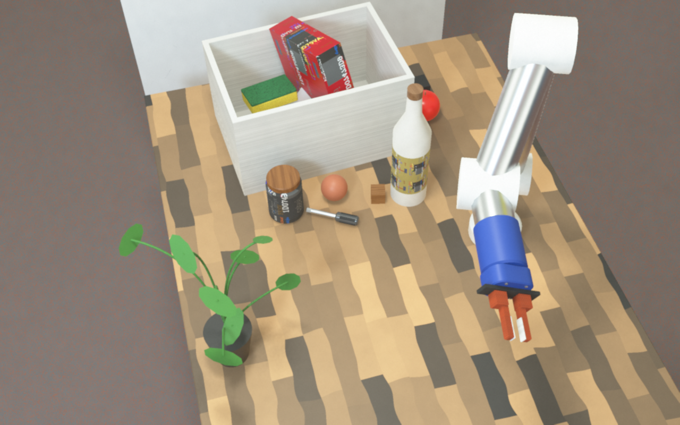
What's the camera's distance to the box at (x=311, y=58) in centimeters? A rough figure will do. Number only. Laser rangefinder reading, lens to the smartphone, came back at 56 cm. 174
